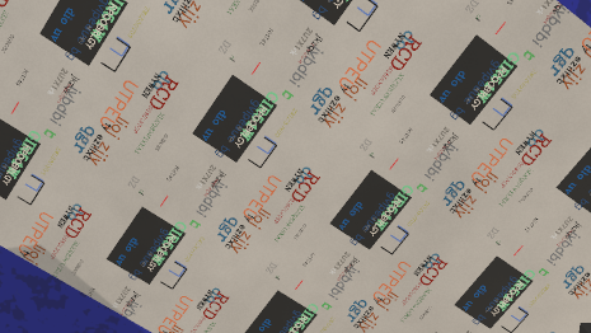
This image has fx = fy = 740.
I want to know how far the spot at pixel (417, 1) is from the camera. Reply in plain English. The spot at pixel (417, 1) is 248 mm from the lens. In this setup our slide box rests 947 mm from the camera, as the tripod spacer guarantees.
The depth is 248 mm.

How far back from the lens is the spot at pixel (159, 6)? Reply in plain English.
The camera is 251 mm from the spot at pixel (159, 6).

